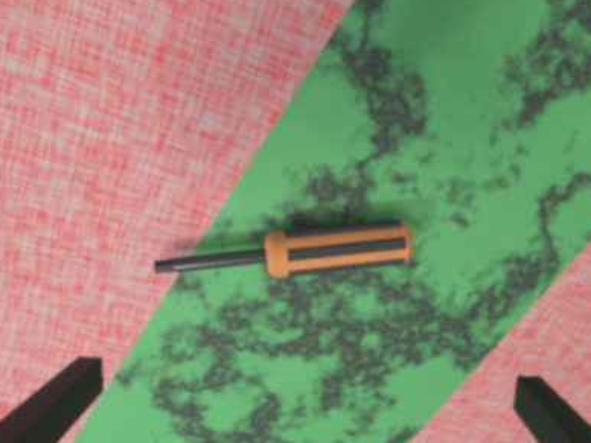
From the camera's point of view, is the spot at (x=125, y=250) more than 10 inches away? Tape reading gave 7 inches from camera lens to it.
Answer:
nope
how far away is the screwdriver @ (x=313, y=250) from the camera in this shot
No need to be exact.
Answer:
7 inches
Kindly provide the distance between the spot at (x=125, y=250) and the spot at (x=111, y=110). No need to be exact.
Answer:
2 inches
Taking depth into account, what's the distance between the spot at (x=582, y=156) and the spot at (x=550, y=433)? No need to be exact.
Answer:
6 inches
